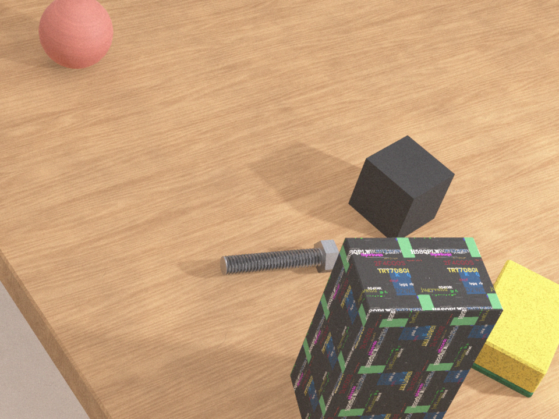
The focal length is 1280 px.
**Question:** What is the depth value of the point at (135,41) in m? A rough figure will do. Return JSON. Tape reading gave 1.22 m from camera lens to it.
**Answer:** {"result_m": 1.22}

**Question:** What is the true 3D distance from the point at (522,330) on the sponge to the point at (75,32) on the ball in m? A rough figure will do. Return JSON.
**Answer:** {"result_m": 0.46}

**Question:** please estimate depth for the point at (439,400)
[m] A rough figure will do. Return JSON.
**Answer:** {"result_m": 0.93}

